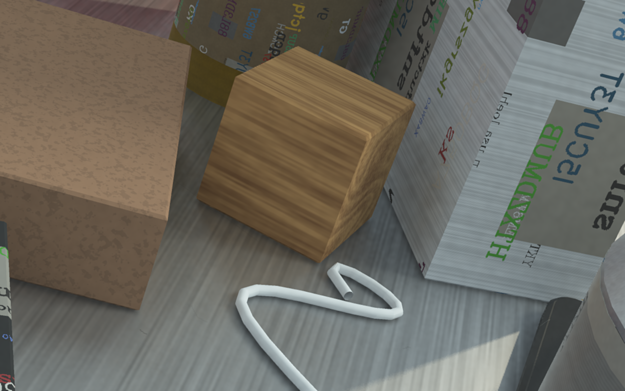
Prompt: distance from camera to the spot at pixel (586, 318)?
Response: 15.2 centimeters

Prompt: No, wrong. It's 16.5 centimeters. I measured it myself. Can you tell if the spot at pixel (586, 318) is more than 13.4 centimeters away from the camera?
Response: yes

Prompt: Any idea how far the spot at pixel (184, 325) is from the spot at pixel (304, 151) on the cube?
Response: 7.4 centimeters

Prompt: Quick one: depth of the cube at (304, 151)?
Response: 40.1 centimeters

